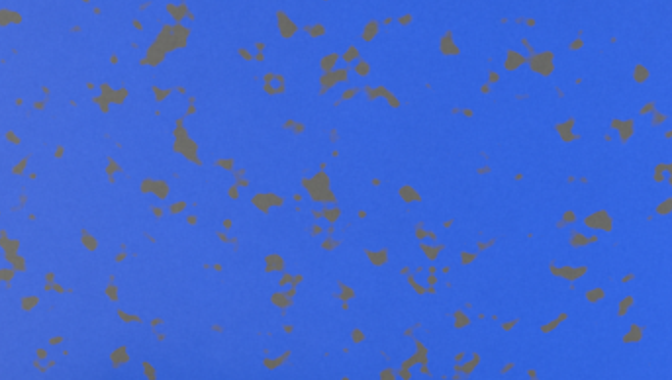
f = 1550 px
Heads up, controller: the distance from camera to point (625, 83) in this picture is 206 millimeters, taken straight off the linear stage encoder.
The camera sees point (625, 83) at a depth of 206 millimeters.
